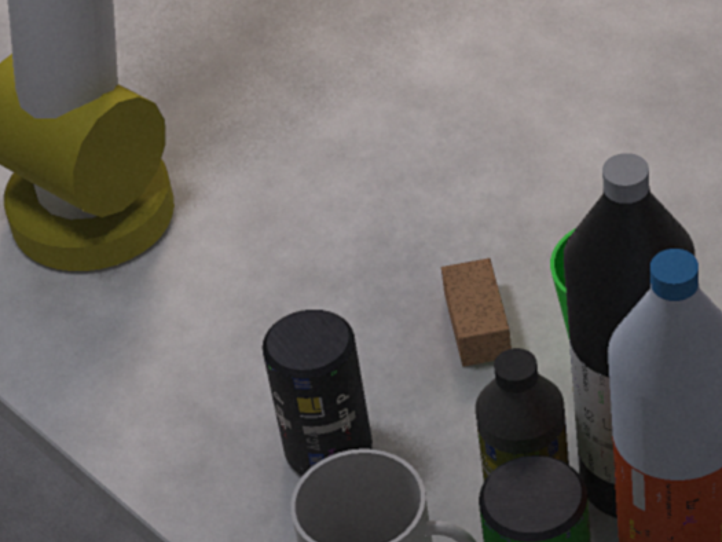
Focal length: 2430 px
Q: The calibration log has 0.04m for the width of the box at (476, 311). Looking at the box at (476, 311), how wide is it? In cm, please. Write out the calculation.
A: Real span = 4.0 cm (from the question)
No estimate is needed, so the answer is 4.0 cm.
